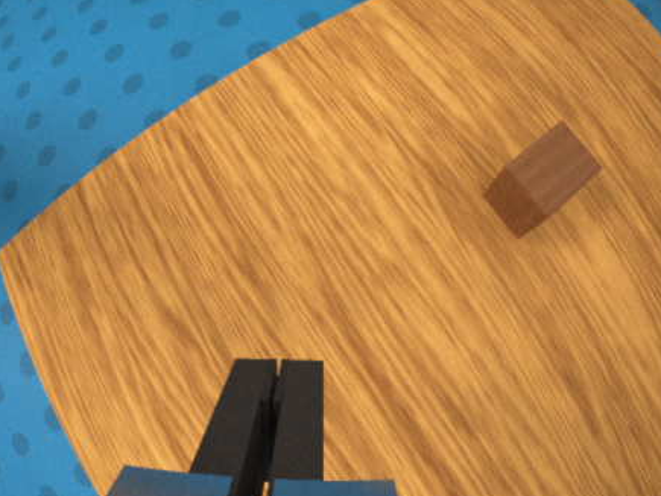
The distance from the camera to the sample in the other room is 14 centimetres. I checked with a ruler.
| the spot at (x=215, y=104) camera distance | 22.5 centimetres. |
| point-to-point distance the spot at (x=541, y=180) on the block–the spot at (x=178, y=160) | 17.6 centimetres. |
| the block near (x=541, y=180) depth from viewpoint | 16.5 centimetres. |
